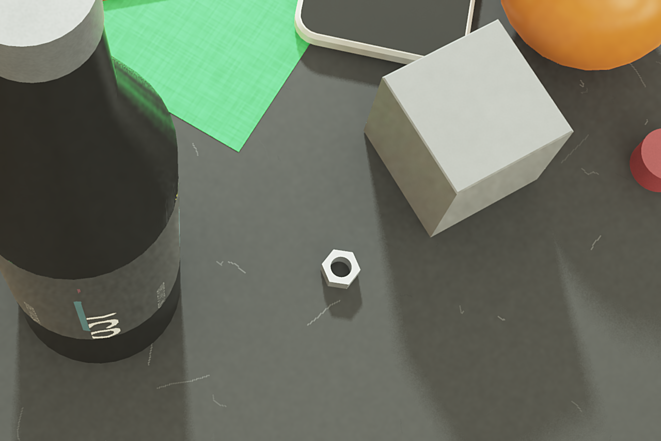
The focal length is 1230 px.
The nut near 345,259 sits 47.3 centimeters from the camera.
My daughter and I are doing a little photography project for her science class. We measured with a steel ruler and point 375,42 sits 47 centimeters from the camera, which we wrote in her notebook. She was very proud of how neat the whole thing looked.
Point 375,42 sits 47 centimeters from the camera.
